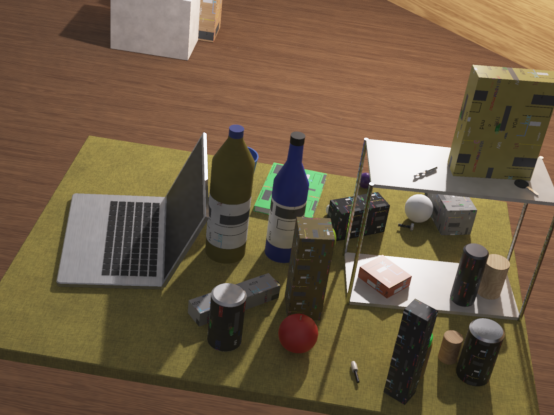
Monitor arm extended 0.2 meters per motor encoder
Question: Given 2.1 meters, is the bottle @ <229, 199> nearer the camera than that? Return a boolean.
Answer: True

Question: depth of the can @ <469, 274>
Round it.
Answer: 1.8 meters

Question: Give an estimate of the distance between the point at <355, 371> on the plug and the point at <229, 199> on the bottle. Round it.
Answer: 0.4 meters

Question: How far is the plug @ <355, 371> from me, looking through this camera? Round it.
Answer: 1.7 meters

